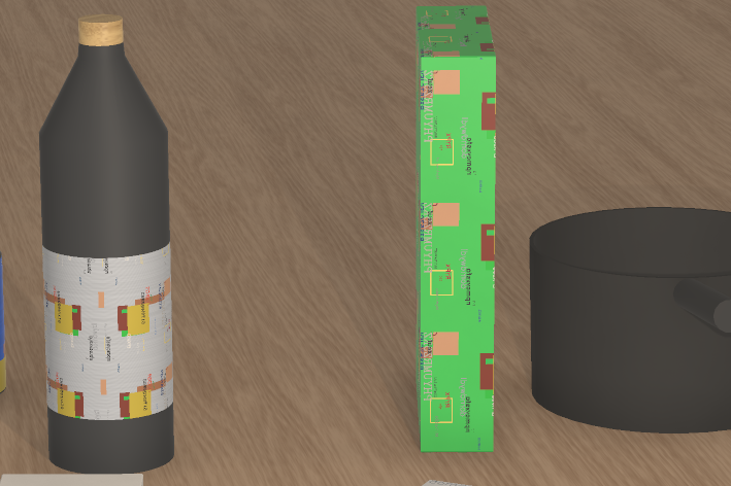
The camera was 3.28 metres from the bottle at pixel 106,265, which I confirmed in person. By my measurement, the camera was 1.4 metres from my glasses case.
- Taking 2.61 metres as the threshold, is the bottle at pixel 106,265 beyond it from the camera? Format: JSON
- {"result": true}
